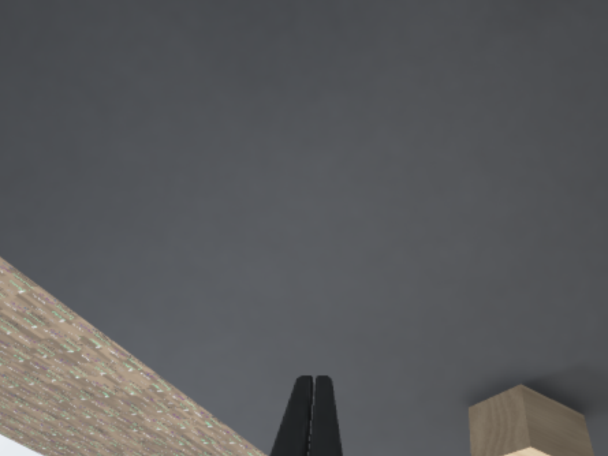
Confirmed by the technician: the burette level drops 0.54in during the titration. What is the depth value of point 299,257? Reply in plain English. Approximately 8.8in.
